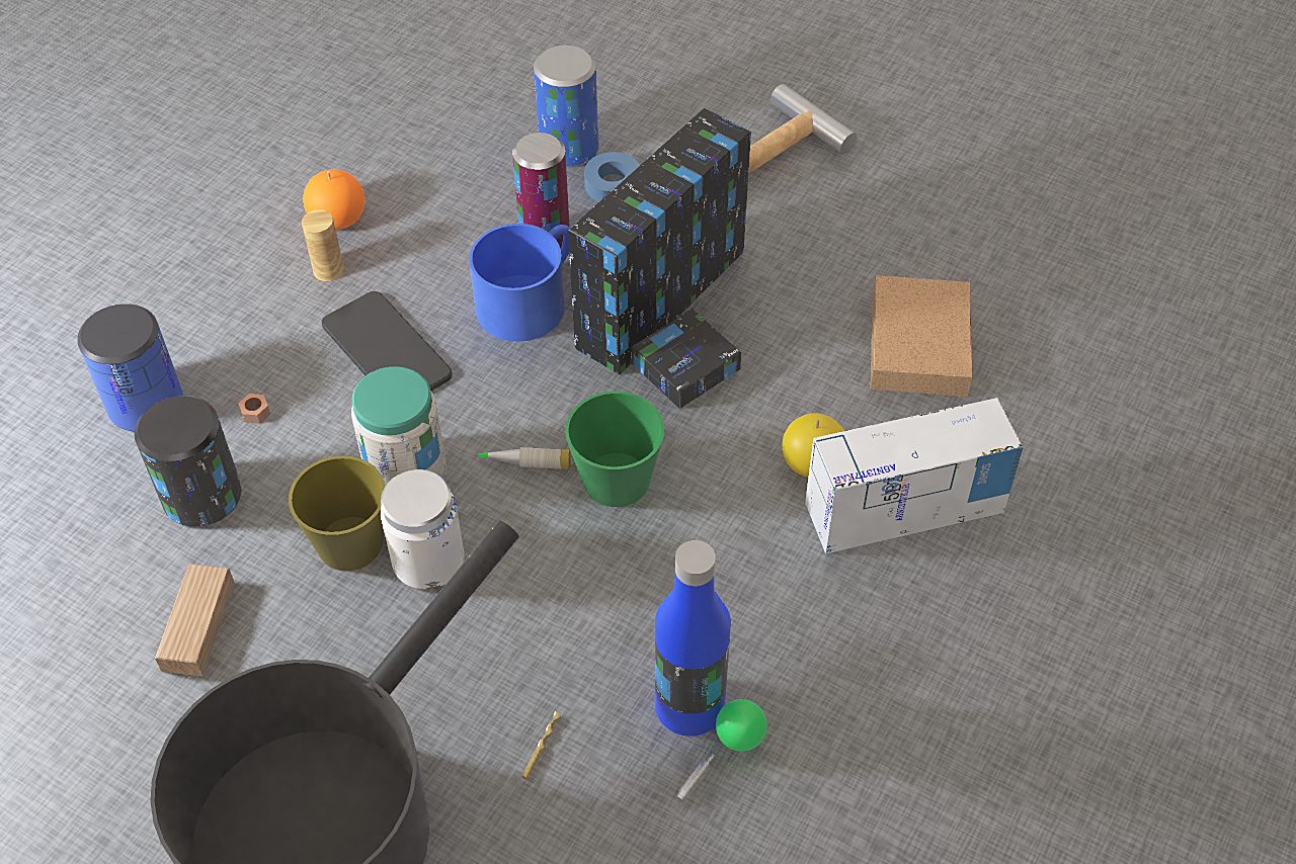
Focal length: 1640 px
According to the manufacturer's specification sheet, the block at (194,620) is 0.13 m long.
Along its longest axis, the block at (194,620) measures 0.13 m.
